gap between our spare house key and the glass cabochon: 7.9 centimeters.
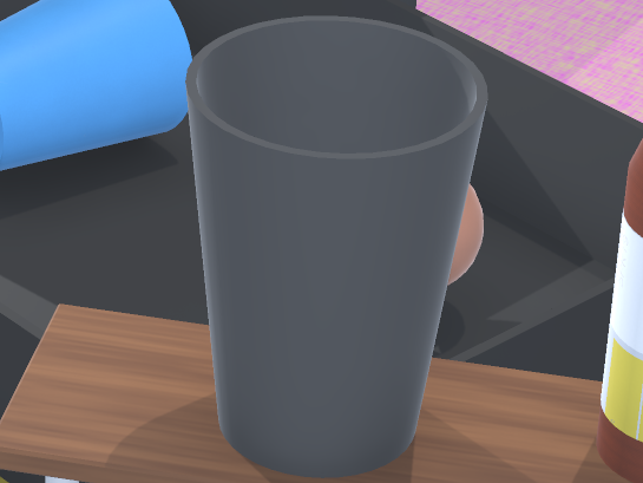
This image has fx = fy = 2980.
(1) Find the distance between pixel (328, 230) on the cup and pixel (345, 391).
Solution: approximately 5.8 centimeters
